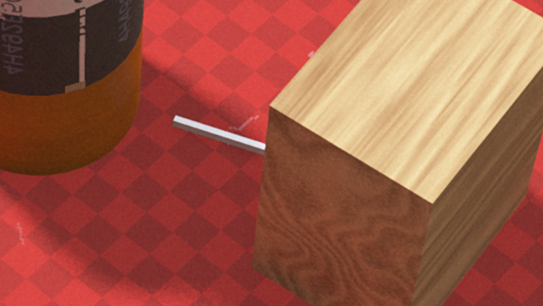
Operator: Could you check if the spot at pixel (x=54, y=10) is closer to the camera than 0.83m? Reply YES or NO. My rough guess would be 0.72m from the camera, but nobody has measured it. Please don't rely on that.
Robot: YES.
